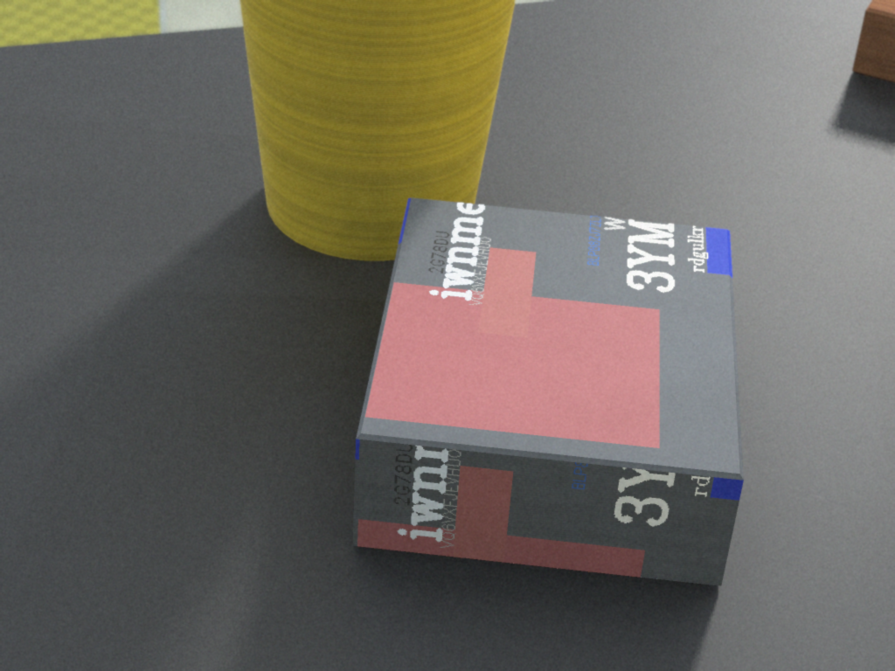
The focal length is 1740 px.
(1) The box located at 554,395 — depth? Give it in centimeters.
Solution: I'd say 33.7 centimeters.
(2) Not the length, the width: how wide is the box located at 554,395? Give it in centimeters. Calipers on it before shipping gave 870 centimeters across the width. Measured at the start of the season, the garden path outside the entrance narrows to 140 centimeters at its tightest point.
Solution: 870 centimeters can't be right. It looks like about 7.2 centimeters.
